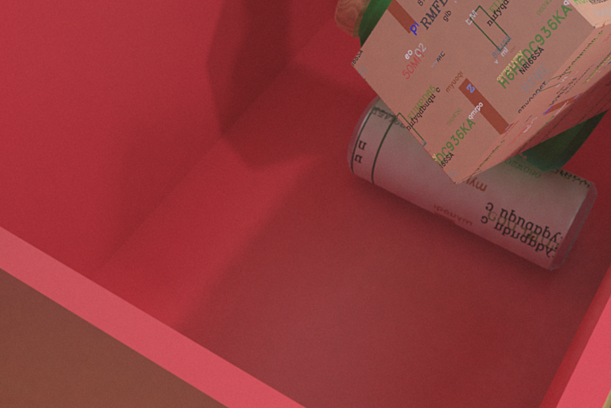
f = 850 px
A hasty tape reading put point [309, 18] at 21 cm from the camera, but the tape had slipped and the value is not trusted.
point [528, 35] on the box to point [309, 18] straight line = 31 cm
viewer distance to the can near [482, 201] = 45 cm
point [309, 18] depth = 57 cm
